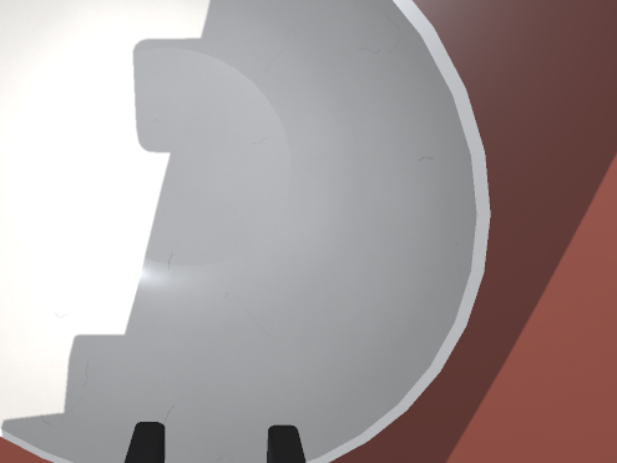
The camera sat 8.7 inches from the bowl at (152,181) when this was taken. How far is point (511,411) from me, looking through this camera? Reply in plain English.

The camera is 10 inches from point (511,411).

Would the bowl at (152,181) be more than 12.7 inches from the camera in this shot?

No.

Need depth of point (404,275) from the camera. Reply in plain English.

That's 7.8 inches.

